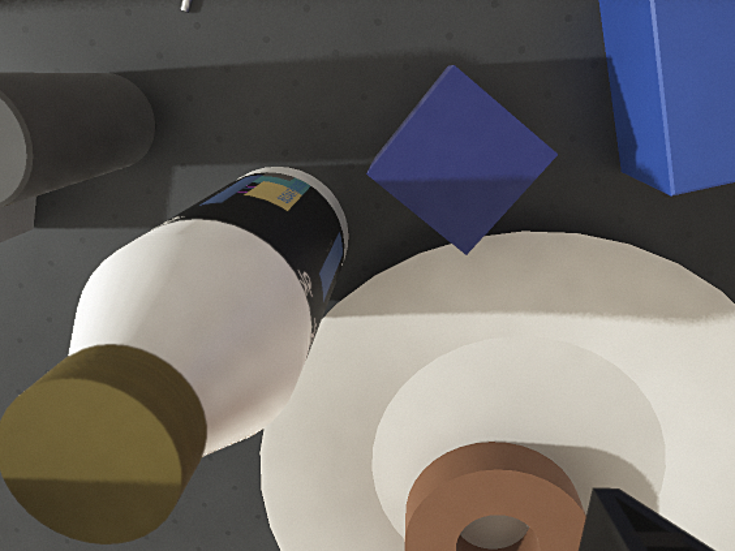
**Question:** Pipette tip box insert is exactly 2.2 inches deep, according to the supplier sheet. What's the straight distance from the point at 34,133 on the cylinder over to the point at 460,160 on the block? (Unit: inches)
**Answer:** 4.5

